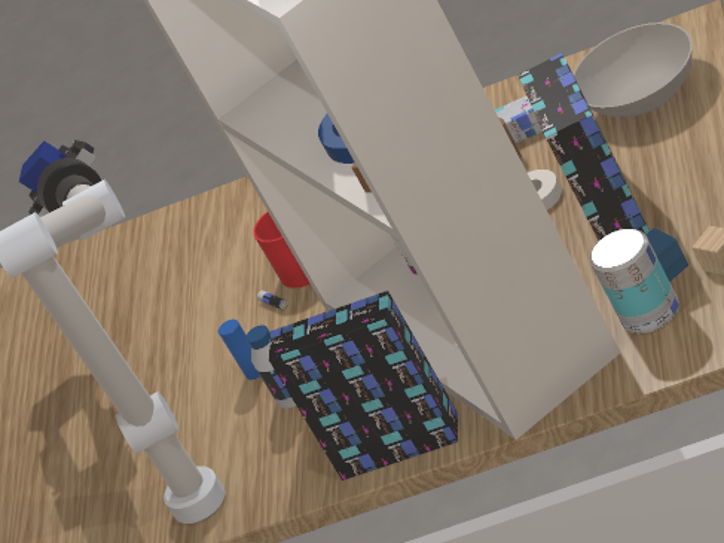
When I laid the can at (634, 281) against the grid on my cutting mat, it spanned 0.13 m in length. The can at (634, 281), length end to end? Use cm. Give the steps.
Actual size = 13.0 cm (as stated)
So the length is 13.0 cm.
